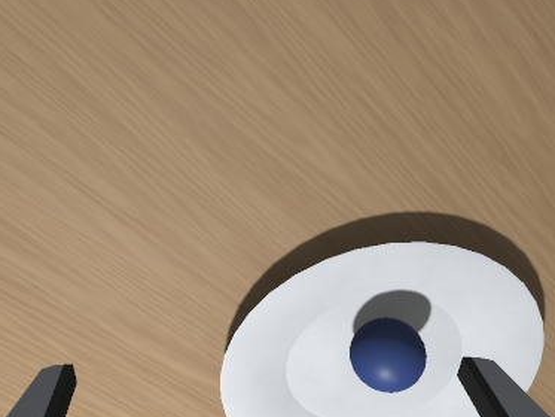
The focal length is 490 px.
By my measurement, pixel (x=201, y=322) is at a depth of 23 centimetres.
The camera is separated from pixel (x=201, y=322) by 23 centimetres.
